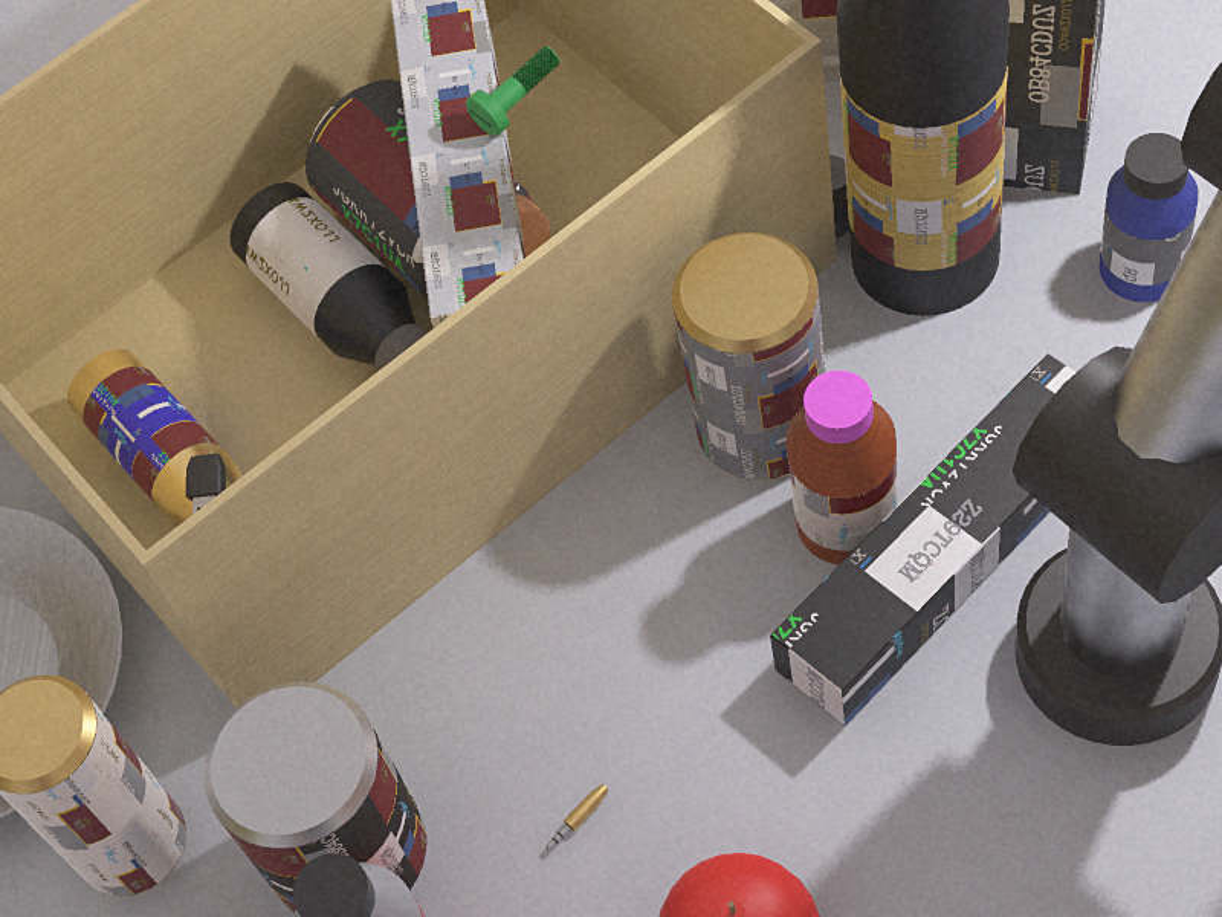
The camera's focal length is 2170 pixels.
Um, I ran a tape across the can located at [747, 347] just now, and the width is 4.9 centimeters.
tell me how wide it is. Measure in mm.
The span of the can located at [747, 347] from edge to edge is 49 millimeters.
